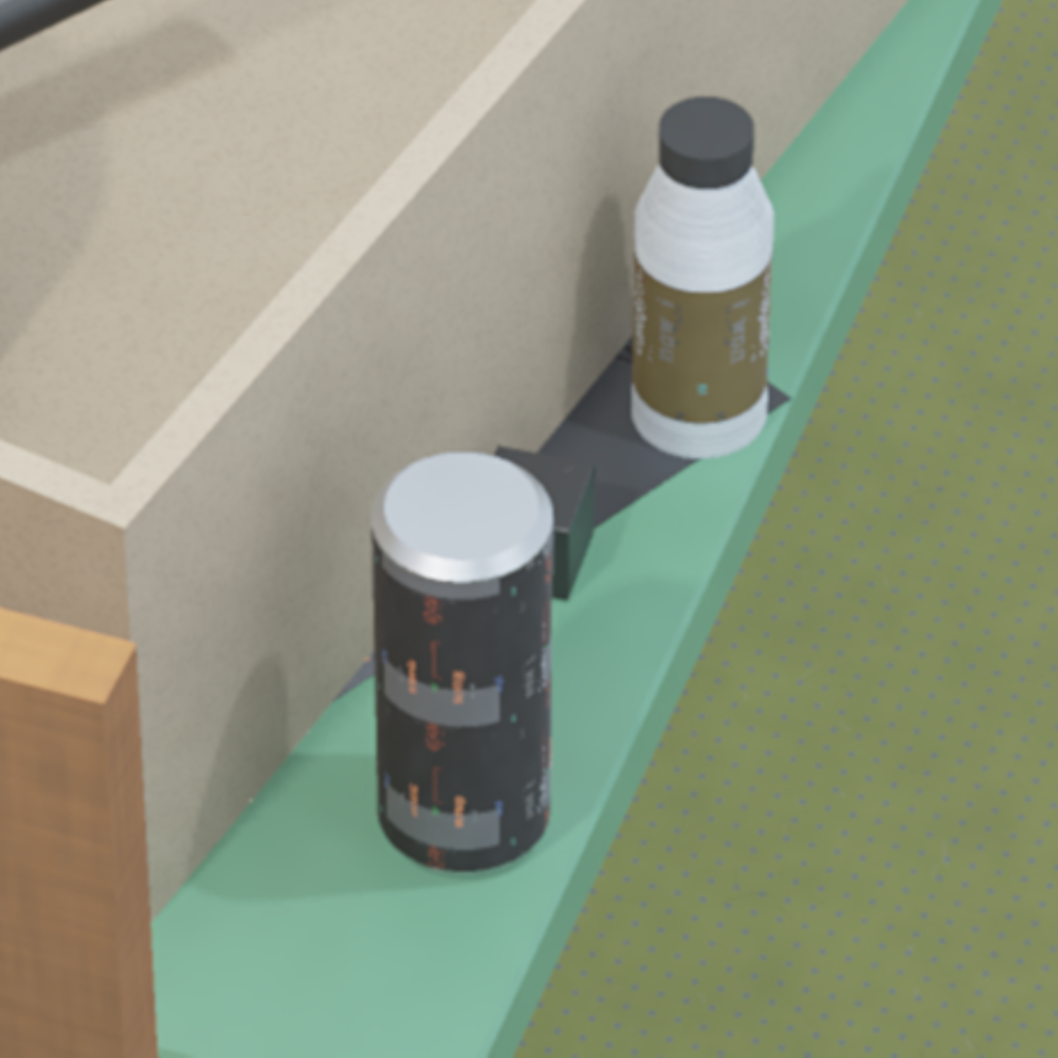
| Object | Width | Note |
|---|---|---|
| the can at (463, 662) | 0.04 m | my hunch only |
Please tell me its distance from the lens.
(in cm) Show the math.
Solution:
Physical span ≈ 5.2 cm
Opposite edges: (374, 664), (550, 664)
Apparent span = 550 − 374 = 176 px
Focal length ≈ 6810 px
Distance from the camera = focal length × physical span / apparent span = 6810 × 5.2 / 176 = 201.2 cm
